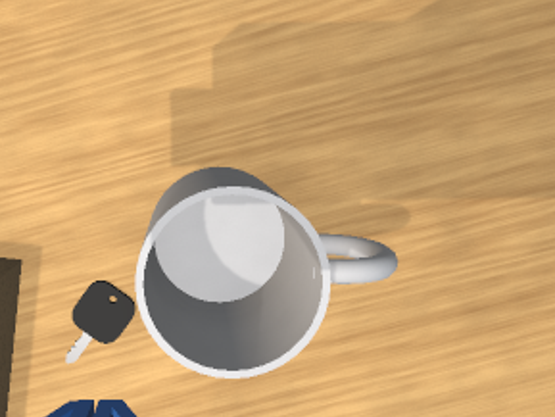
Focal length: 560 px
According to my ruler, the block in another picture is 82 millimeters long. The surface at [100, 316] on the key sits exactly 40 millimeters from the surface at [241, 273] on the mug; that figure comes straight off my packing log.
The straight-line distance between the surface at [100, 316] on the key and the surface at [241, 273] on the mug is 40 millimeters.
